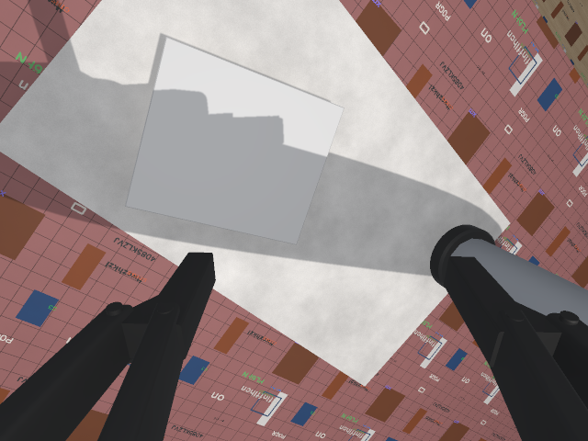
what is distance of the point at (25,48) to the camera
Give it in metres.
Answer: 0.297 m
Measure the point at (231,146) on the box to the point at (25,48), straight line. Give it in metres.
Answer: 0.176 m
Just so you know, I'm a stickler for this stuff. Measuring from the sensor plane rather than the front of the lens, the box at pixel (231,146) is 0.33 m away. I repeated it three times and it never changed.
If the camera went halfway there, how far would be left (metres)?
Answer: 0.165 m
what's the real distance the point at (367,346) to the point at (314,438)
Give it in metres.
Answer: 0.155 m
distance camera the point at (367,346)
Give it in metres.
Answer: 0.499 m
